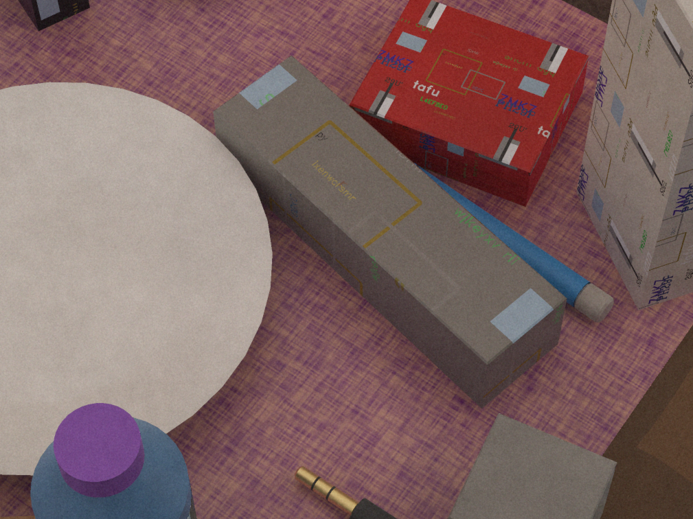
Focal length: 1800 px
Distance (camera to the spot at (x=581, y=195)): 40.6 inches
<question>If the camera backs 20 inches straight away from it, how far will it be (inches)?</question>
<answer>60.6 inches</answer>
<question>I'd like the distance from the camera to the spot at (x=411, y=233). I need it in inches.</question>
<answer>38 inches</answer>
